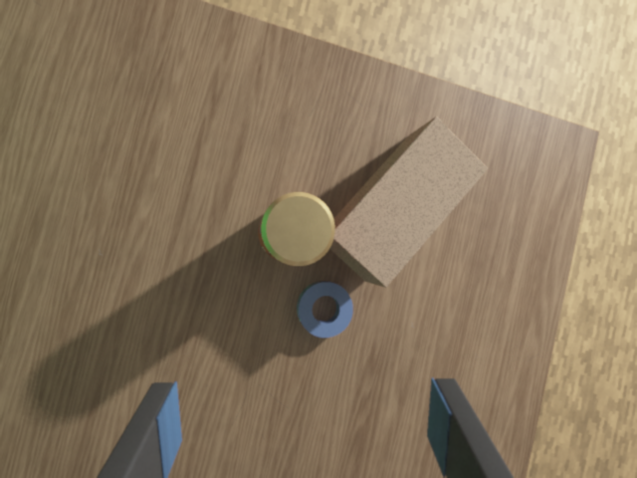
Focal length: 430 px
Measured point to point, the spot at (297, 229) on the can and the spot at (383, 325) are 8 inches apart.
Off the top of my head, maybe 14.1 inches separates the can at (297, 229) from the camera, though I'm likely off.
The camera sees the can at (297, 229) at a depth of 15 inches.
